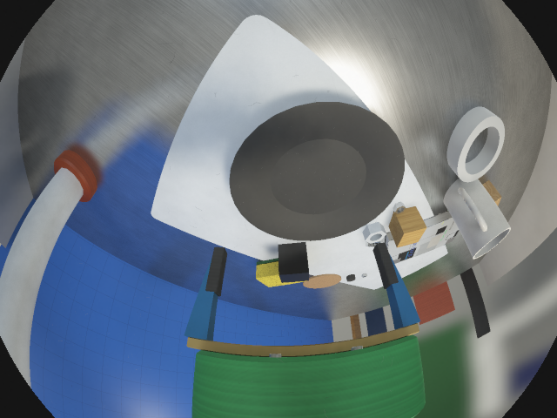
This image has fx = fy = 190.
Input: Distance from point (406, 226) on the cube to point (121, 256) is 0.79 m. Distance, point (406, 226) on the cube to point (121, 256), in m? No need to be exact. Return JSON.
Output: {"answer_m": 0.79}
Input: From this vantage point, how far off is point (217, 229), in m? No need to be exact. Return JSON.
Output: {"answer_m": 0.35}
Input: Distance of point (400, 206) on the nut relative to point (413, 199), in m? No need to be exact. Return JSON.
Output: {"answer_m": 0.04}
